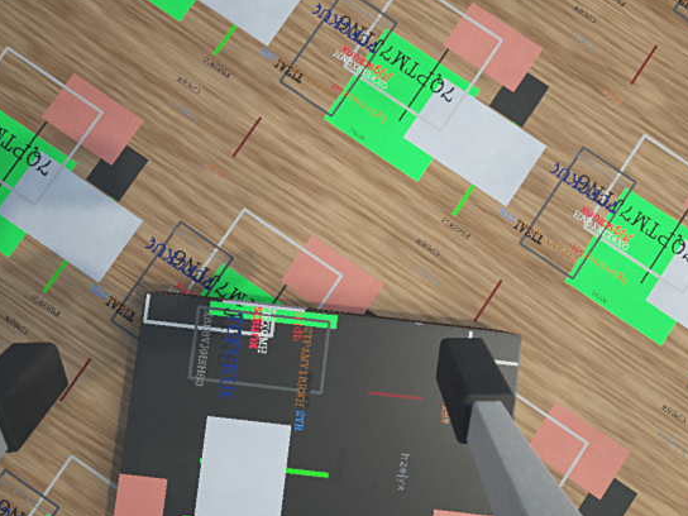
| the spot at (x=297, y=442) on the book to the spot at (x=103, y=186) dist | 17 cm |
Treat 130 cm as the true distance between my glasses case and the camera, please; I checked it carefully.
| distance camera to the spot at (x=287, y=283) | 24.6 cm |
